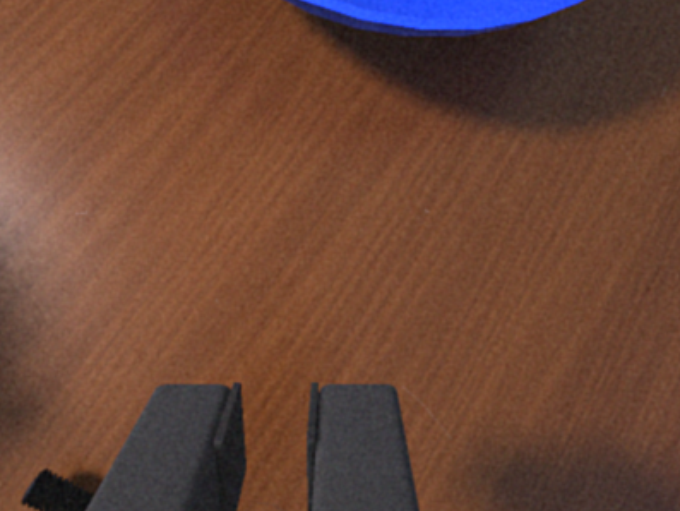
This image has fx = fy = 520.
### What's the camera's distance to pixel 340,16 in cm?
13.7 cm

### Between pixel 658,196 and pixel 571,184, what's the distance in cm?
3.4 cm

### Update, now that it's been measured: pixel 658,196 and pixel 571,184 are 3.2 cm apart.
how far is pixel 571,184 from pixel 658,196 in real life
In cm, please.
3.2 cm

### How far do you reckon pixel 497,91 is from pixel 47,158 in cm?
14.4 cm

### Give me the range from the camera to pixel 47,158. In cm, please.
15.3 cm

